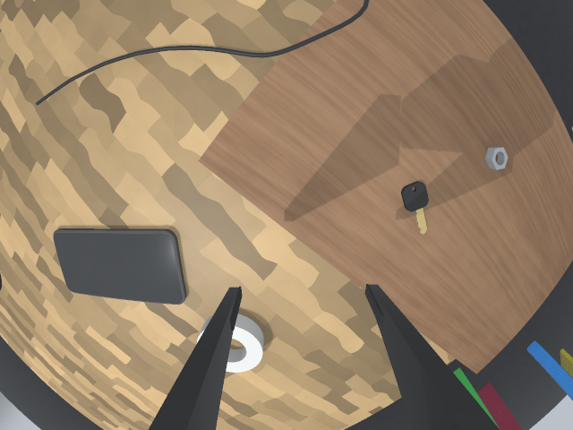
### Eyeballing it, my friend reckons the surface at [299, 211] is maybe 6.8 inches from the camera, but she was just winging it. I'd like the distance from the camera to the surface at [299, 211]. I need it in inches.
8.4

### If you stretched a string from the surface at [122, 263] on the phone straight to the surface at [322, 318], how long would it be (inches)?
7.5

